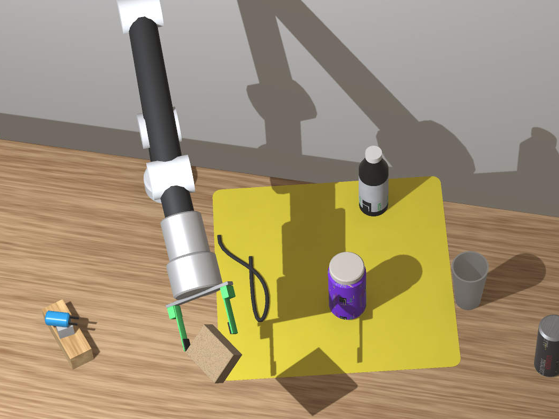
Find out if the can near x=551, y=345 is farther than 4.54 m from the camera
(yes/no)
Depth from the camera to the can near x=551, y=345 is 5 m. yes
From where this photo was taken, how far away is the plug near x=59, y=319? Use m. 5.13
